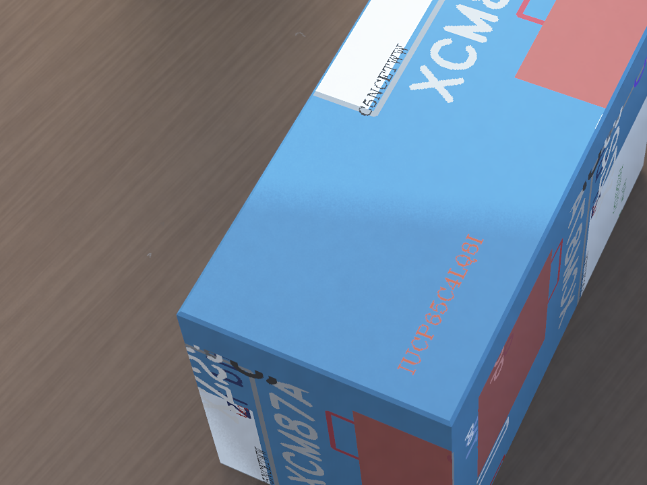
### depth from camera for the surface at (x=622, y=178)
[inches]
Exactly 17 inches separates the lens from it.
It's 17 inches away.

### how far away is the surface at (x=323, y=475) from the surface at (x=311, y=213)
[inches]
Straight line: 2.7 inches.

